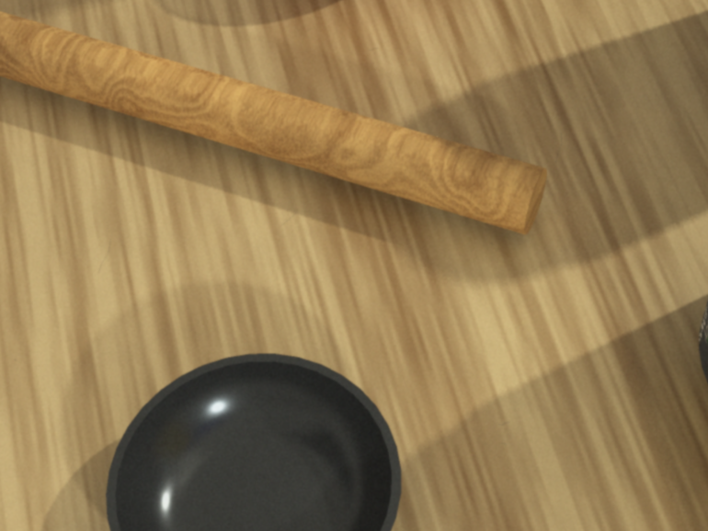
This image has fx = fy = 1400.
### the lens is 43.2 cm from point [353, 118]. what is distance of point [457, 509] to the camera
roughly 38.1 cm

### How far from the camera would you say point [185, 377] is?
roughly 38.7 cm

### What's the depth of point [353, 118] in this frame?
43.2 cm

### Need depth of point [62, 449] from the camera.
roughly 39.9 cm

